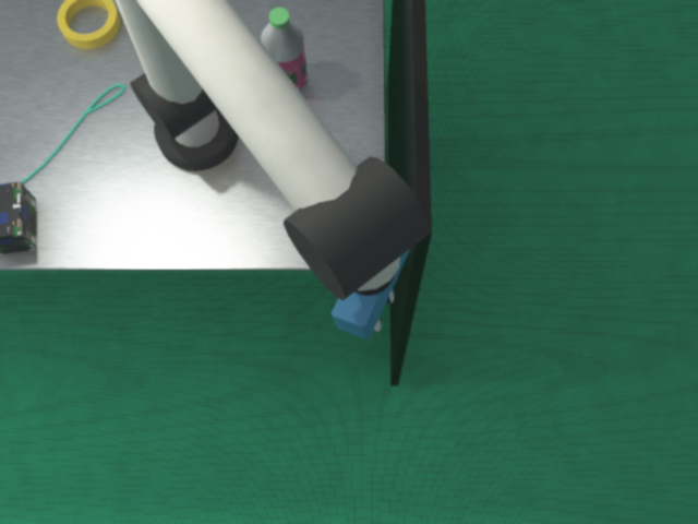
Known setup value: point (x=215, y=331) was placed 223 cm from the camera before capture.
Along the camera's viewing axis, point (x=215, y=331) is 223 cm out.
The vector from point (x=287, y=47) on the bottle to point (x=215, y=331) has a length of 110 cm.
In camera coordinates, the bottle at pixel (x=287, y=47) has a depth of 129 cm.
